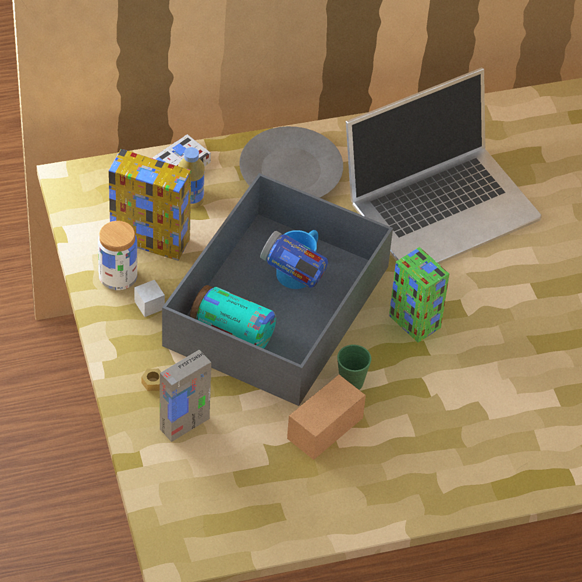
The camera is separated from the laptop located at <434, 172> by 461 cm.
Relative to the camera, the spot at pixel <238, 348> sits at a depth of 419 cm.
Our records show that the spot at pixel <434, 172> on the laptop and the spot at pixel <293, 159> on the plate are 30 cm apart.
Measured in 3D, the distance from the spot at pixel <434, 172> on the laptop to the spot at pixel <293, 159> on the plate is 30 cm.
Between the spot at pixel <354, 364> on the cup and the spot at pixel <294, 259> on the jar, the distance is 24 cm.
